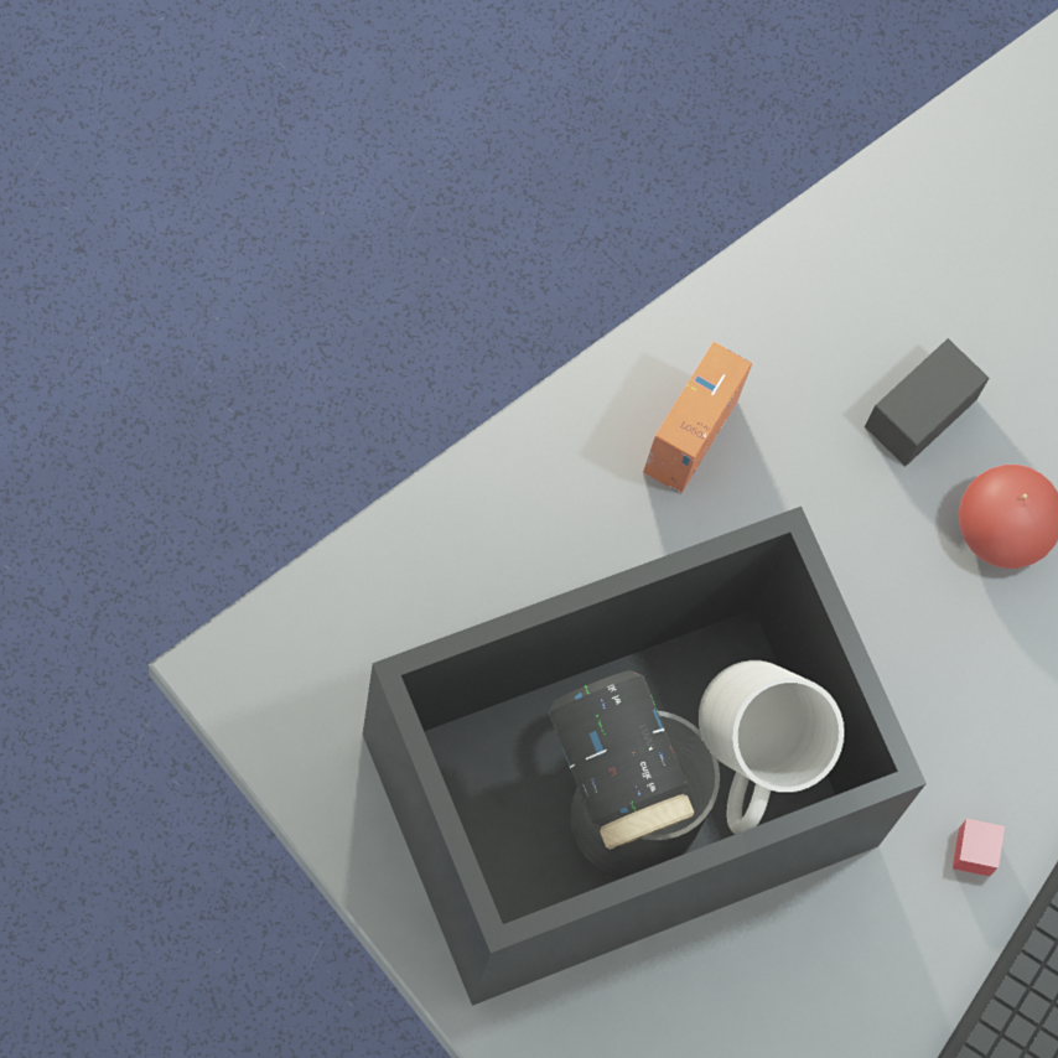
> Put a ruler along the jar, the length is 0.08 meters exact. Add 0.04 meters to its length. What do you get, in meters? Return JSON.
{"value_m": 0.12}
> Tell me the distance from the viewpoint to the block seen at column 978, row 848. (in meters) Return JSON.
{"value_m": 1.86}
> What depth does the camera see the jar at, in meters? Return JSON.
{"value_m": 1.72}
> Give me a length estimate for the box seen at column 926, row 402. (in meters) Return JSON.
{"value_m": 0.07}
